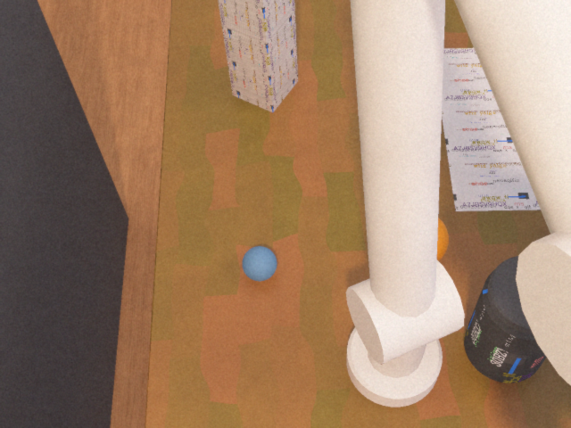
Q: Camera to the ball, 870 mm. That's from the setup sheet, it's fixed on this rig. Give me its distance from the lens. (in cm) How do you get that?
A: Depth = 87.0 cm (given)
No estimate is needed, so the answer is 87.0 cm.
